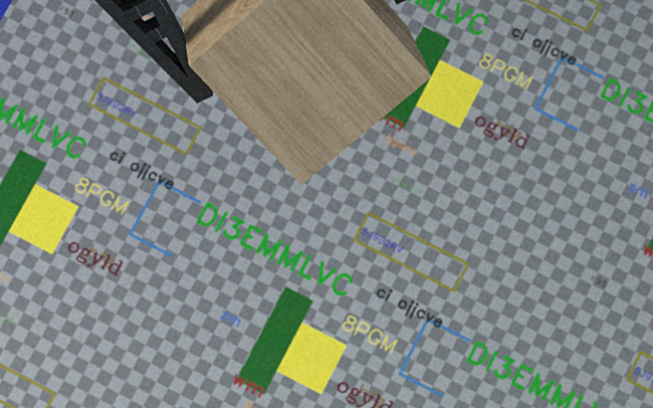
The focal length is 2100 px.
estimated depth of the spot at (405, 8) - 60.2 inches
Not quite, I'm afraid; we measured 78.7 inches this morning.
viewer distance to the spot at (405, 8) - 78.7 inches
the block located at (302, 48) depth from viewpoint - 23.9 inches
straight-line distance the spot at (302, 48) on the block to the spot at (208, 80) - 1.1 inches
